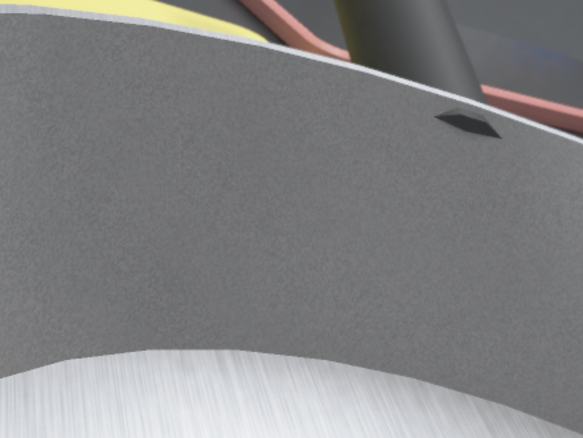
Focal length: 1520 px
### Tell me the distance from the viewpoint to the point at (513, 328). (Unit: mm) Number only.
254

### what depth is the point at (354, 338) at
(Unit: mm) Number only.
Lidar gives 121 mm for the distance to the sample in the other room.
244

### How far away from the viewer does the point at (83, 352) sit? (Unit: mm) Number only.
214

